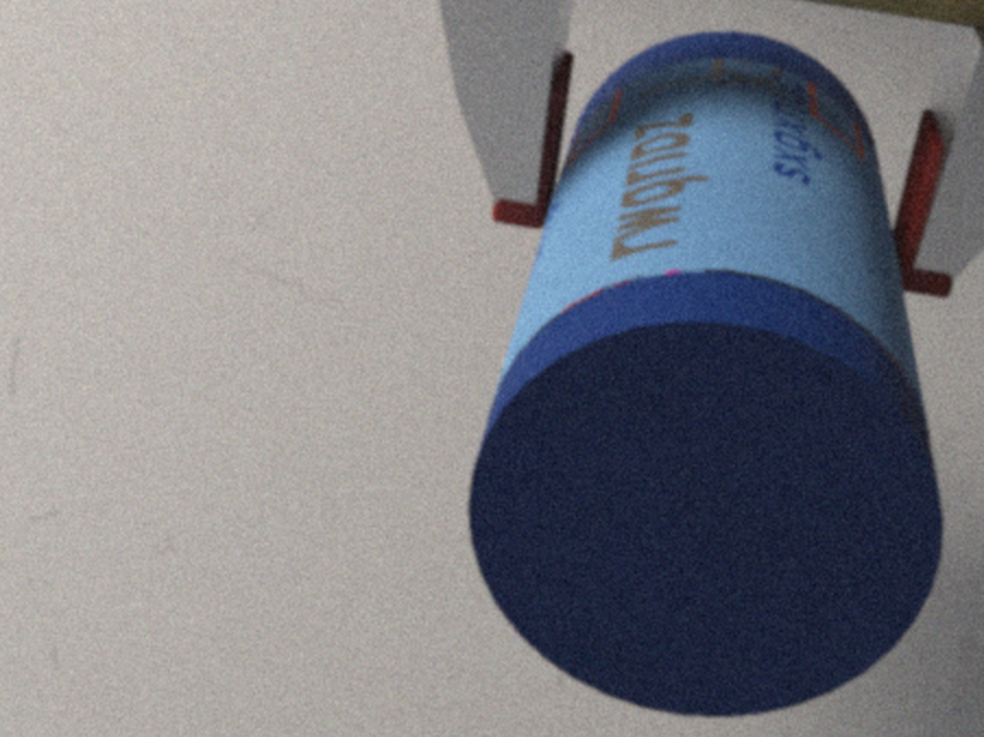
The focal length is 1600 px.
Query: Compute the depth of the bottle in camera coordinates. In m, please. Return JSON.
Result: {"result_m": 0.214}
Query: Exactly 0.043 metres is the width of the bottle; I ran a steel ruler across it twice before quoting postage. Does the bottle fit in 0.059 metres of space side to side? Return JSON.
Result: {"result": true}
